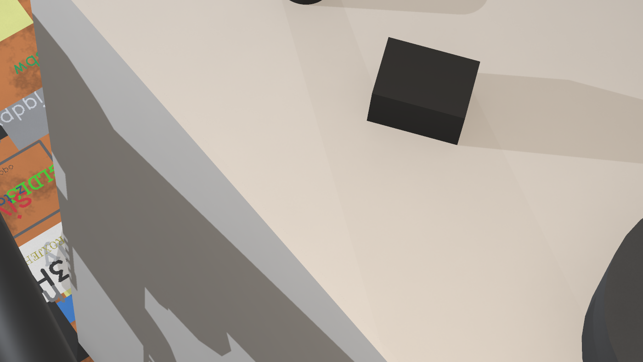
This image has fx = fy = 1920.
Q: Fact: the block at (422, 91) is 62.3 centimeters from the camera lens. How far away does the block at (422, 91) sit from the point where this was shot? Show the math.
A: Distance from the camera = 62.3 cm (given)
Answer: 62.3 cm
